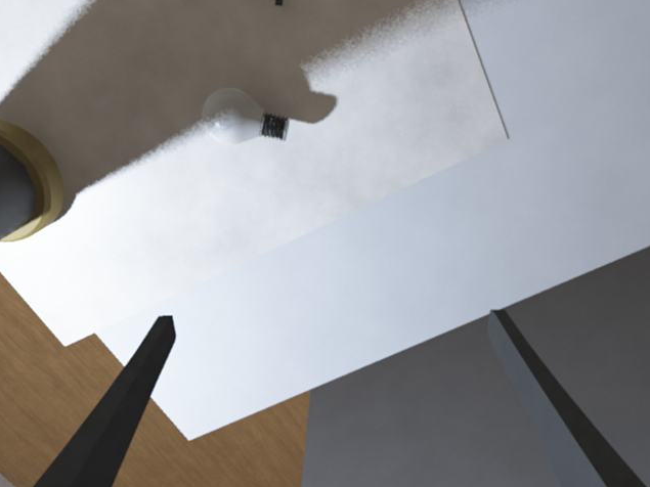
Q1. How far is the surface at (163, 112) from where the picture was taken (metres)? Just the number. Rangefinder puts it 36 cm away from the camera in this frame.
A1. 0.36

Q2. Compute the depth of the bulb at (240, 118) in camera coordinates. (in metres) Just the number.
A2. 0.323

